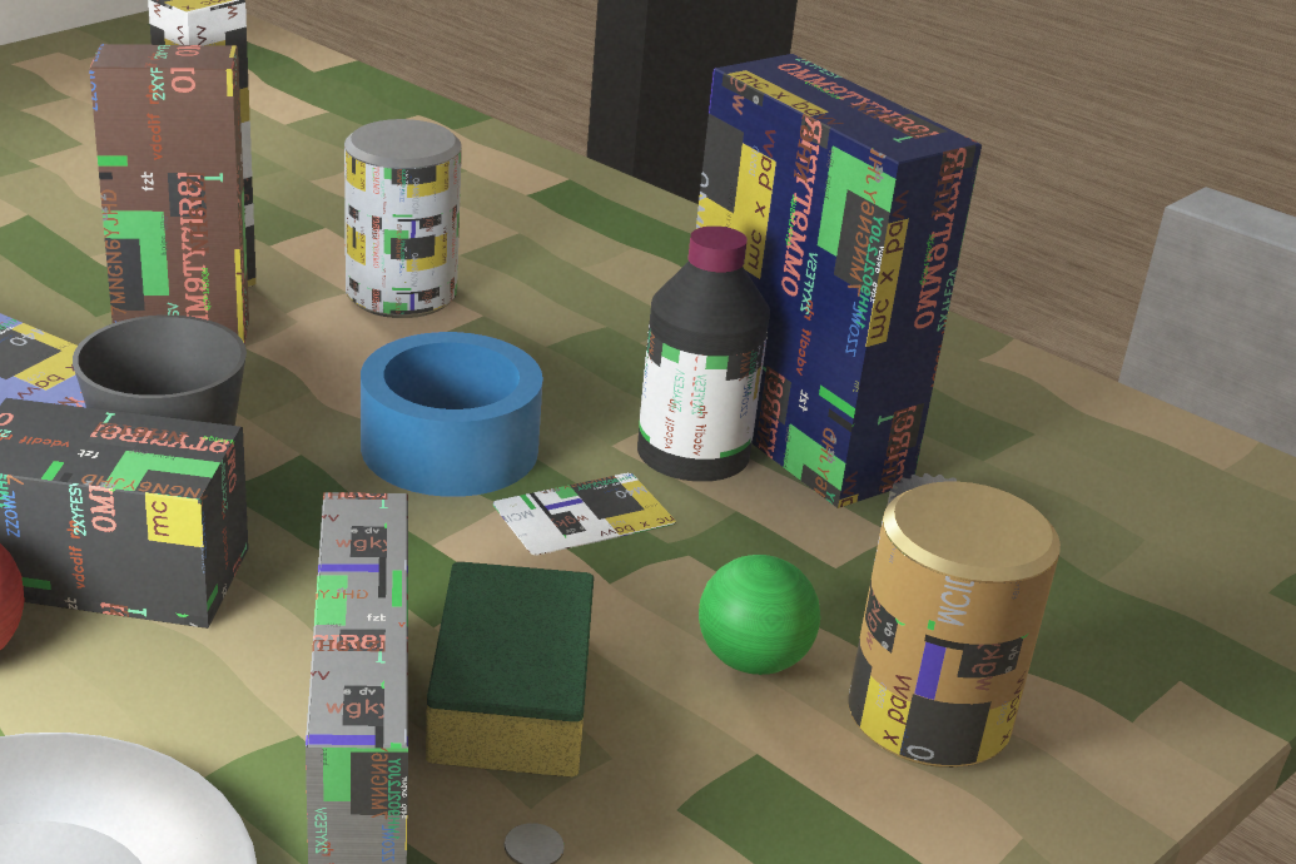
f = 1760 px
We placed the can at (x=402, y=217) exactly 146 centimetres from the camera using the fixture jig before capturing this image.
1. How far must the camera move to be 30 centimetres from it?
116 centimetres
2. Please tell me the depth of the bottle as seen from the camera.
~125.3 centimetres
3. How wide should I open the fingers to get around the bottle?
~8.4 centimetres
